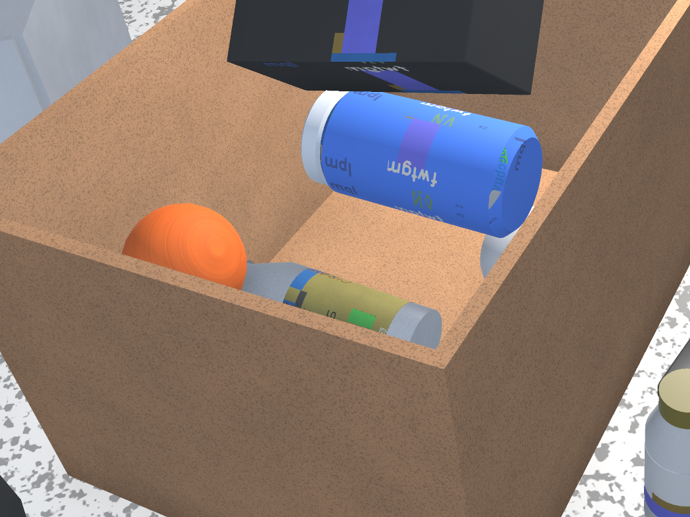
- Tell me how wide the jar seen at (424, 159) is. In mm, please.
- ~71 mm
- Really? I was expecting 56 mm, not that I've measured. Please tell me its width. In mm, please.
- ~71 mm
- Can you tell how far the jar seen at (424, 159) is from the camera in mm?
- ~678 mm
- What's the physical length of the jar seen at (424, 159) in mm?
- ~158 mm
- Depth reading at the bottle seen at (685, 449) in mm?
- ~563 mm
